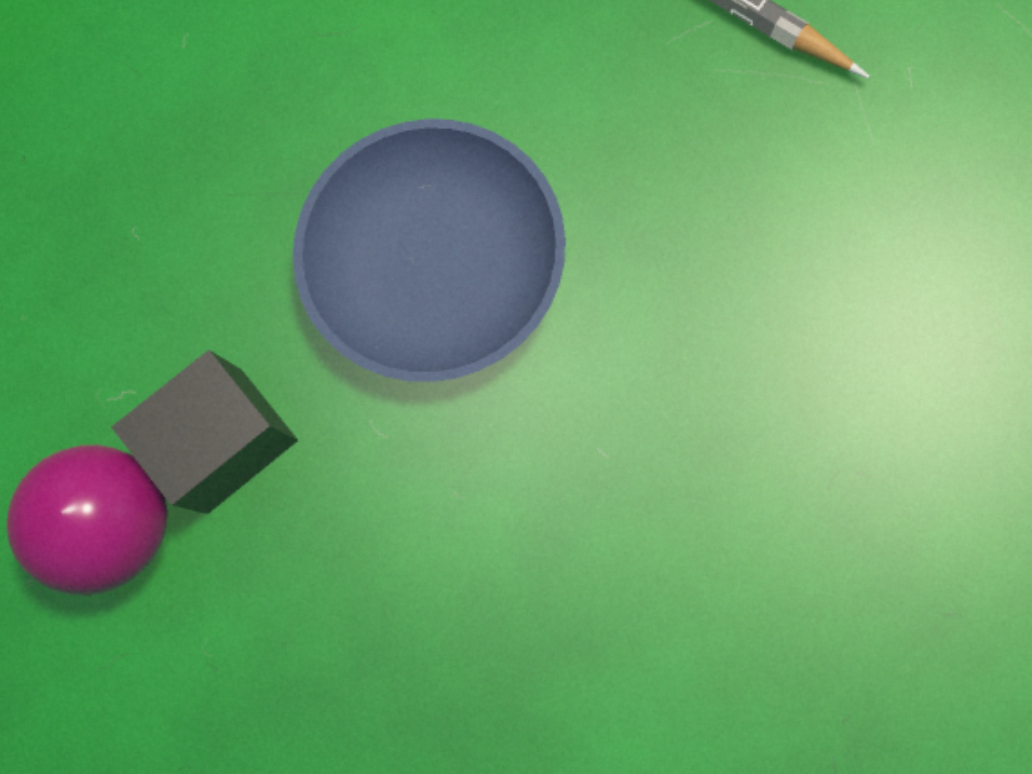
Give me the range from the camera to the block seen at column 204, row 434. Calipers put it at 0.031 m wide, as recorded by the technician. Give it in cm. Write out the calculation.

Physical size ≈ 3.1 cm (your figure)
Opposite edges: (151, 477), (258, 391)
Size in pixels = √((258 − 151)² + (477 − 391)²) = 137 px
Focal length ≈ 1450 px
Distance = focal length × physical size ÷ size in pixels = 1450 × 3.1 ÷ 137 = 32.8 cm
